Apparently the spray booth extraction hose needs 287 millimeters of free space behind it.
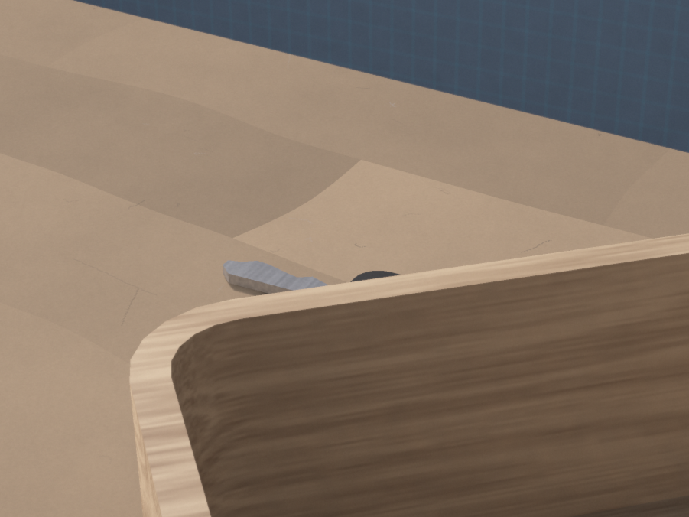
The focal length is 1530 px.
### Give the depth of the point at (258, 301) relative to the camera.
Approx. 227 millimeters.

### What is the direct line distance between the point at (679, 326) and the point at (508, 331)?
Approx. 29 millimeters.

